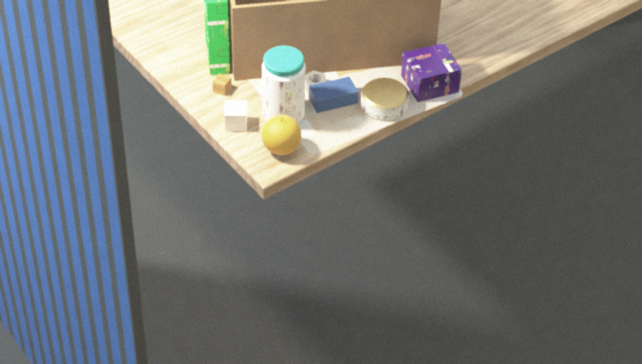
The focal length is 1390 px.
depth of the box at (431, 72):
2.5 m
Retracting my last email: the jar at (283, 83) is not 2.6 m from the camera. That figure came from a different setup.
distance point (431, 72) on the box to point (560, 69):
1.5 m
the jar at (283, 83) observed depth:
2.4 m
